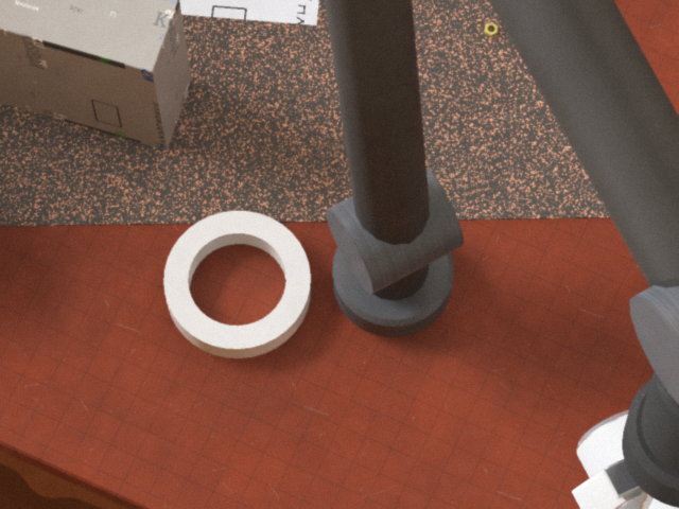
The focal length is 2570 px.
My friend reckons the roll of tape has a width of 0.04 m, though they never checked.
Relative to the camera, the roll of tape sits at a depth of 1.99 m.
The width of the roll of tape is 0.11 m.
